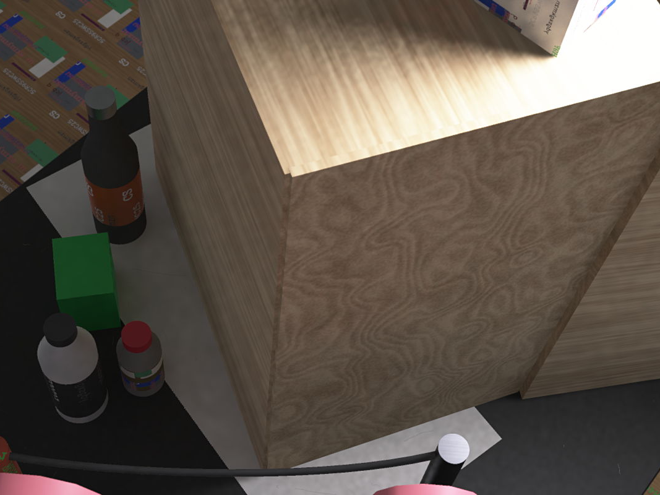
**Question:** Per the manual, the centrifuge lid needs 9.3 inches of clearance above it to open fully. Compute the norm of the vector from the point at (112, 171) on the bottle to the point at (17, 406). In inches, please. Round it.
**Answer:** 11 inches.

